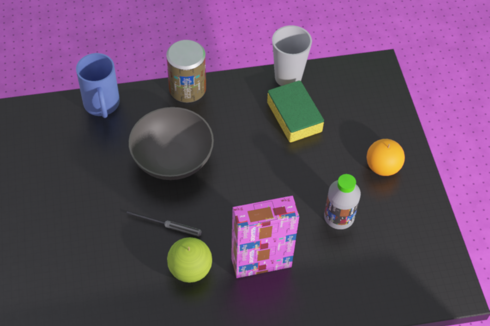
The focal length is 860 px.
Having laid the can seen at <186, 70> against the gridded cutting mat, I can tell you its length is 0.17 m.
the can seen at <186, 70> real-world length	0.17 m.
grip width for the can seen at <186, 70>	0.1 m.
